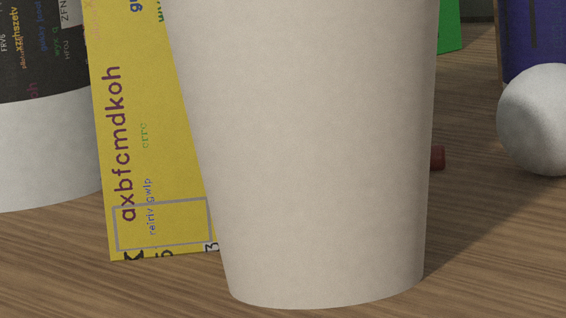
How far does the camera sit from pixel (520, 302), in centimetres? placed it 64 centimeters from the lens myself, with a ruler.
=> You said it's 64 cm.
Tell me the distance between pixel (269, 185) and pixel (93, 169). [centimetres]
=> I get 23.3 cm.
